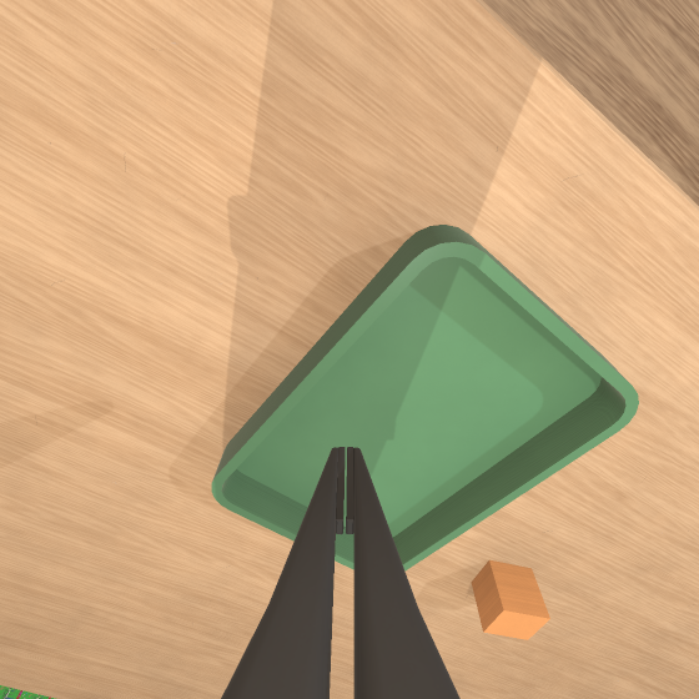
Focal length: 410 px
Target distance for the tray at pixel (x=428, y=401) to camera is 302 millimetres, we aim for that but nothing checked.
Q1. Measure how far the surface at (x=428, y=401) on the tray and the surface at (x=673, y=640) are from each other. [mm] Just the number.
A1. 399

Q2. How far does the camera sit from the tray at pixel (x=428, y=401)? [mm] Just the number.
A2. 253

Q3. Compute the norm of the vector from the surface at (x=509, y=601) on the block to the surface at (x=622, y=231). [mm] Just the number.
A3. 274

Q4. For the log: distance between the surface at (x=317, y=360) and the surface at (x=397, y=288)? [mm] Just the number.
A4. 57

